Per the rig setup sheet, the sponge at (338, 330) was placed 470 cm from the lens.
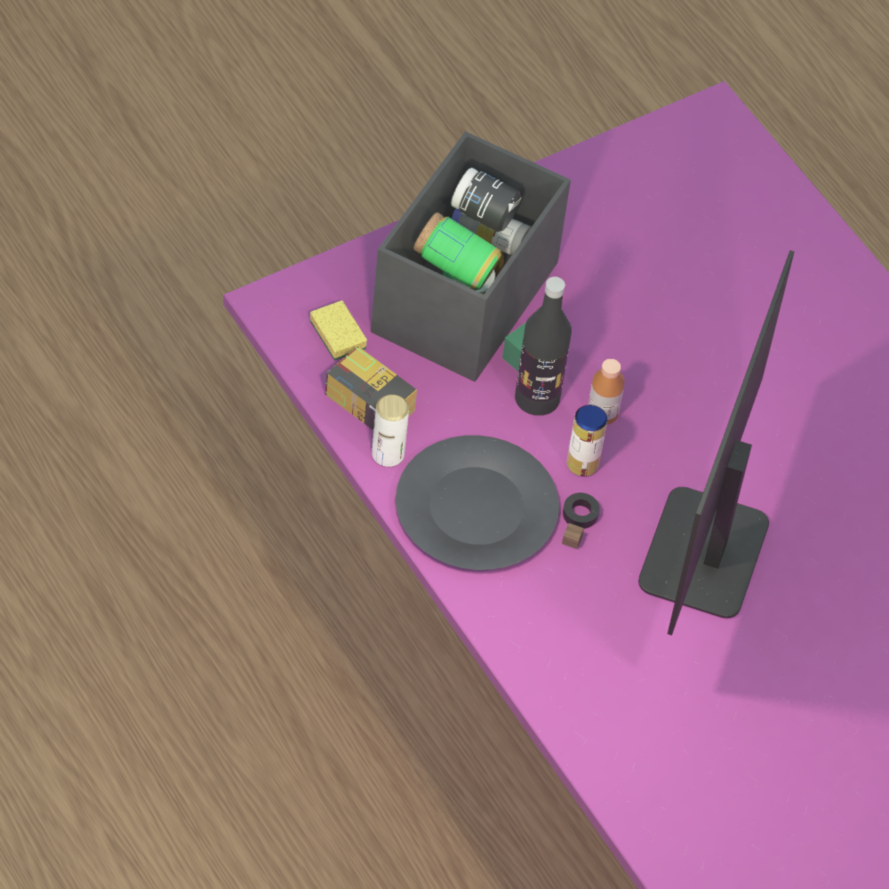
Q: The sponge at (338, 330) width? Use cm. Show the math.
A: Depth ≈ 470.0 cm (as stated)
Opposite edges: (322, 340), (354, 320)
Apparent span = √((354 - 322)² + (340 - 320)²) = 38 px
Focal length ≈ 3220 px
Actual span = depth · apparent span / focal length = 470.0 · 38 / 3220 = 5.5 cm
